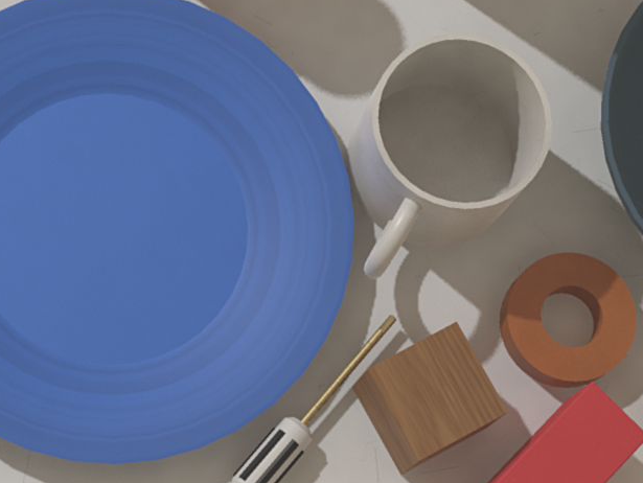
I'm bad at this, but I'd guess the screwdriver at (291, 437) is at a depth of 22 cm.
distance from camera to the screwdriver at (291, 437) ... 117.9 cm.
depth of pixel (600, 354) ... 121.1 cm.
